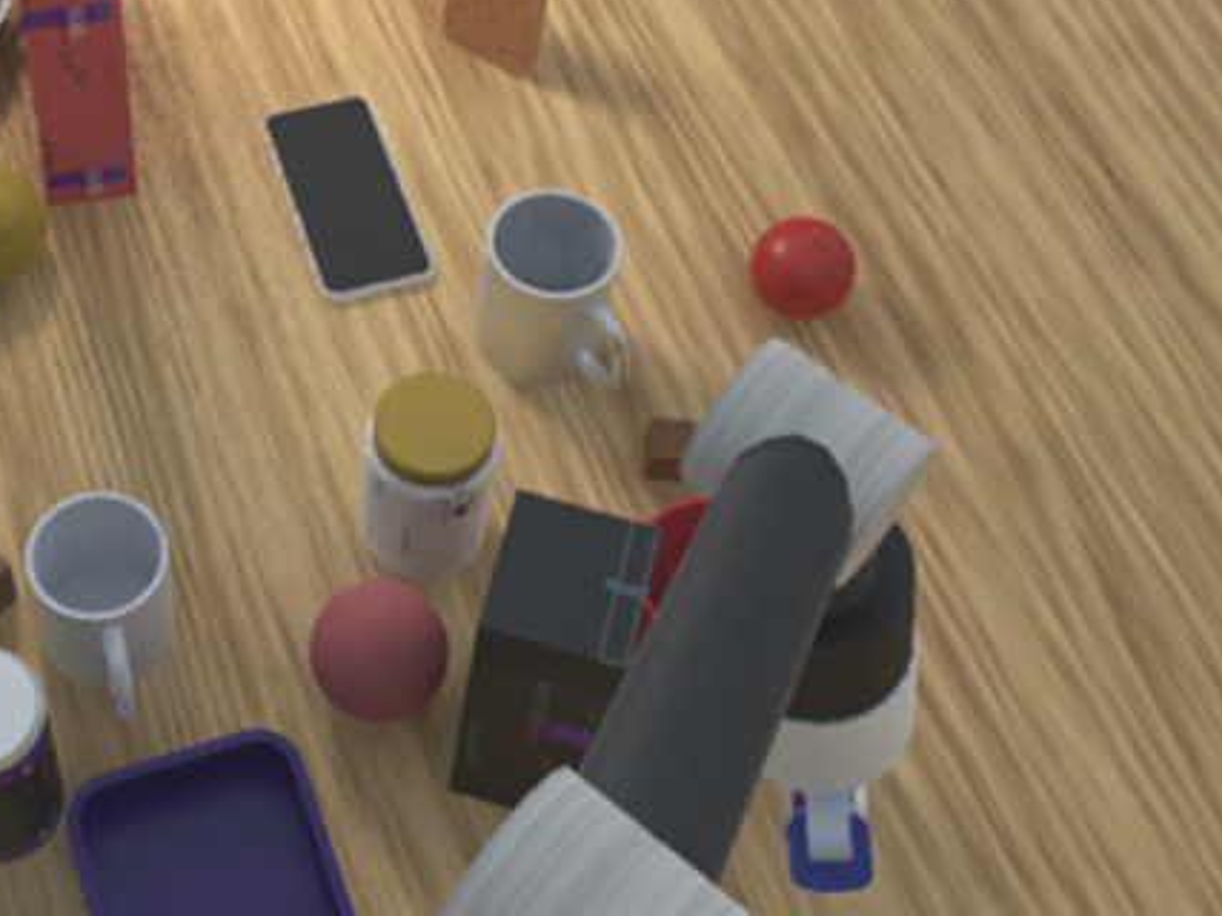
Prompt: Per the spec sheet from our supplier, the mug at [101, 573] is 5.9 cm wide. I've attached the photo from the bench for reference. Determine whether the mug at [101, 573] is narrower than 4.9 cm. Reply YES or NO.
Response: NO

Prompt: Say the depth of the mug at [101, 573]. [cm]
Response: 98.4 cm

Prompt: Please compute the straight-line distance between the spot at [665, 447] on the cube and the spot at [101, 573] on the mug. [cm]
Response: 27.9 cm

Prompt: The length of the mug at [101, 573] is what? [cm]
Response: 8.8 cm

